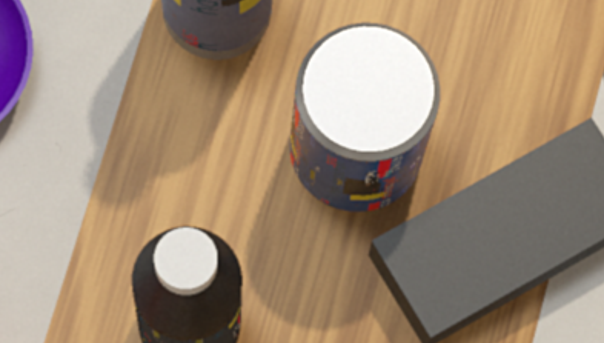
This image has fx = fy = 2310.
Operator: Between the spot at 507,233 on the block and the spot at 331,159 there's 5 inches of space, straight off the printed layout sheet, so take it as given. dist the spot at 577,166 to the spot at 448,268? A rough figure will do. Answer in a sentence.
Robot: The 3D distance between the spot at 577,166 and the spot at 448,268 comes to 4 inches.
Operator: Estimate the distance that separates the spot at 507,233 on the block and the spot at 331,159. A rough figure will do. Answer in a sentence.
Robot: Measured point to point, the spot at 507,233 on the block and the spot at 331,159 are 5 inches apart.
